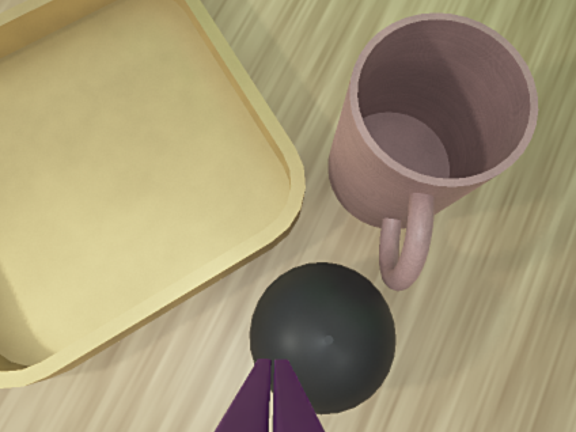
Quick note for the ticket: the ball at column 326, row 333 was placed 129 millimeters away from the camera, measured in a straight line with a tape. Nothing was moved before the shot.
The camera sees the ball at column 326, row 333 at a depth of 129 millimeters.
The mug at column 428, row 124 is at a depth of 189 millimeters.
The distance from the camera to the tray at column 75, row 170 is 186 millimeters.
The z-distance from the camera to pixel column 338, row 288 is 137 millimeters.
